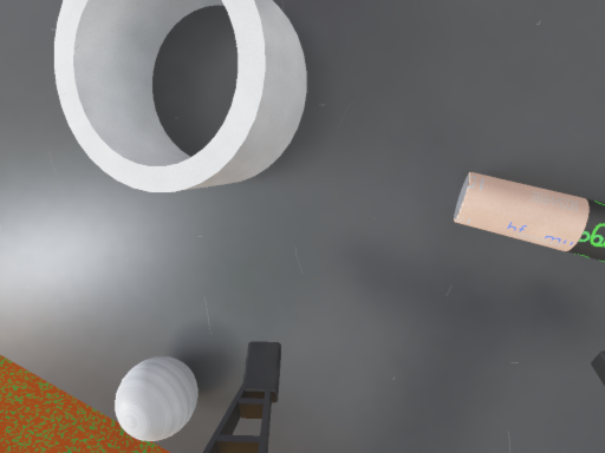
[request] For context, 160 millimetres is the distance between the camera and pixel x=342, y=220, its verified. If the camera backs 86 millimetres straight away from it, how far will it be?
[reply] 246 millimetres
